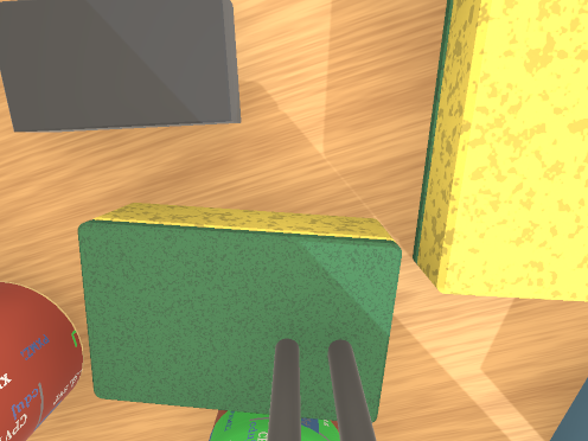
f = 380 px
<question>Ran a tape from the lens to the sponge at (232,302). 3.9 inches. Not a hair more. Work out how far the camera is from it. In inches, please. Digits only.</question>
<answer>3.9</answer>
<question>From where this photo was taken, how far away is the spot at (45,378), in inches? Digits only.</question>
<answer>4.5</answer>
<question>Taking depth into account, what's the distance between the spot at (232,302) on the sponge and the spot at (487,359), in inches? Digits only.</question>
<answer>3.8</answer>
